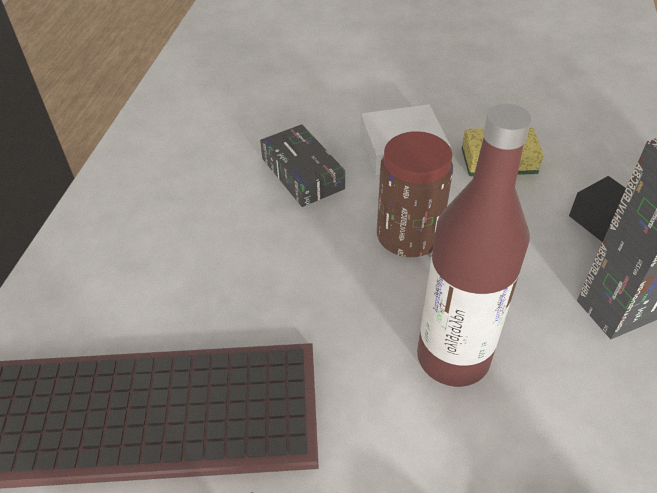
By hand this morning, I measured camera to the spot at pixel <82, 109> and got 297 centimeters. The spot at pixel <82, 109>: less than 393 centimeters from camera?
yes
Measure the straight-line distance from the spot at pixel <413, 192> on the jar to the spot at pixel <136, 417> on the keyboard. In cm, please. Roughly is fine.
about 41 centimeters
